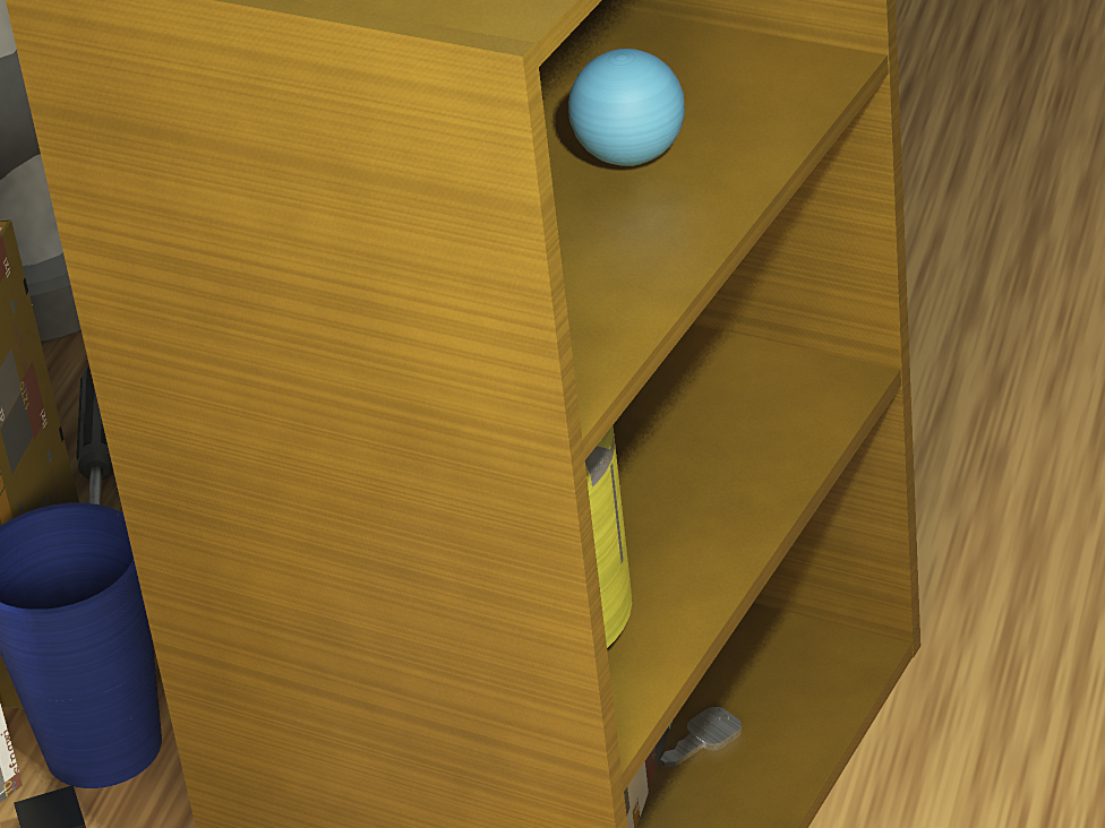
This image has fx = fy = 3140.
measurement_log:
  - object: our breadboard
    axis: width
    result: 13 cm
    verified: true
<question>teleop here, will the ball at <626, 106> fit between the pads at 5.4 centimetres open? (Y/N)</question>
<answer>Y</answer>
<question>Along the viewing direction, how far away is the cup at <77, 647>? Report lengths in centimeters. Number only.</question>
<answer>121.7</answer>
